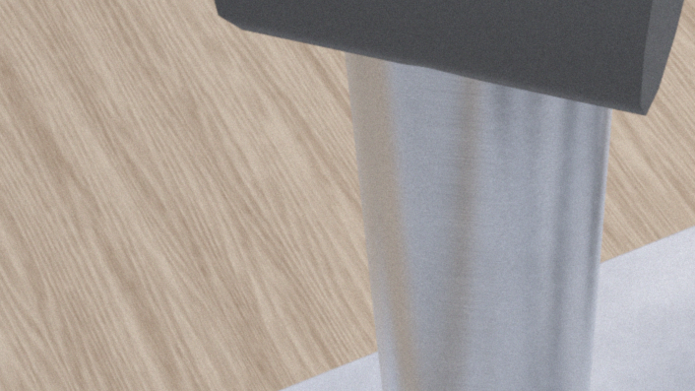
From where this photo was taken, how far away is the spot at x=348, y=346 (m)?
1.879
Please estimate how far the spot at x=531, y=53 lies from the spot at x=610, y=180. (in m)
1.738
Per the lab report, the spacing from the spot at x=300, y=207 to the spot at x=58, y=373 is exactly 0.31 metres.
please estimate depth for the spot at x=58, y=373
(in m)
1.844
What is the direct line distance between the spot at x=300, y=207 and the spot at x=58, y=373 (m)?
0.31
